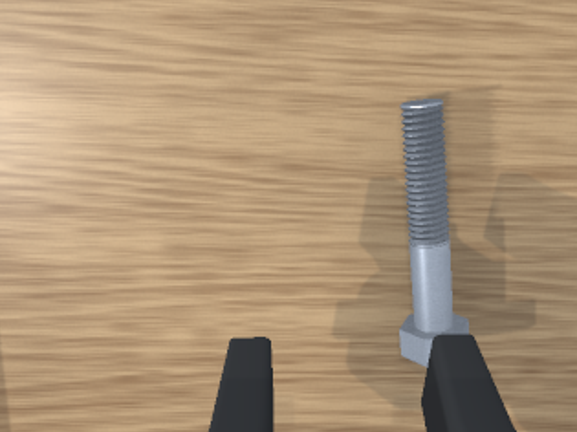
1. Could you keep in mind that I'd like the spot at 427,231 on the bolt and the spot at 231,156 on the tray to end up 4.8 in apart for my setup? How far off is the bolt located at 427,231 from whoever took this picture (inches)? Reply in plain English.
Measured from the camera, the bolt located at 427,231 is 7.3 in away.
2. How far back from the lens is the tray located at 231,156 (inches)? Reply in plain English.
The distance between the lens and the tray located at 231,156 is 7.5 in.
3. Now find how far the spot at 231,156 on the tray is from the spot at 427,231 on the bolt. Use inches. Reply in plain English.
The distance from the spot at 427,231 on the bolt to the spot at 231,156 on the tray is 2.3 in.
